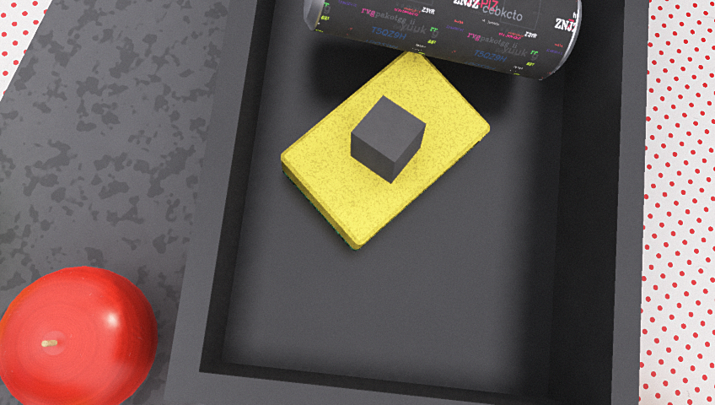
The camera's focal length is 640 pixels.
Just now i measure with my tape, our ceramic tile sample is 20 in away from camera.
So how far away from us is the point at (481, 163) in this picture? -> roughly 14.3 in
